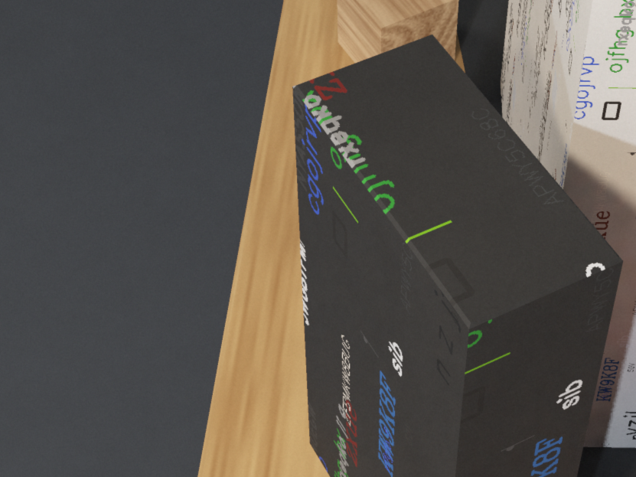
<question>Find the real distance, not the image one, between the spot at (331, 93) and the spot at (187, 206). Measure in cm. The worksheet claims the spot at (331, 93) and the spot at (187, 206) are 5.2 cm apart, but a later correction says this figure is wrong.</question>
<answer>Roughly 139 cm.</answer>
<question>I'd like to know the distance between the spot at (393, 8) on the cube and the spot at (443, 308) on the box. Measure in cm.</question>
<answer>I get 26 cm.</answer>
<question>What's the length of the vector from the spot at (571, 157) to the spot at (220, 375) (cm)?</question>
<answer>16.8 cm</answer>
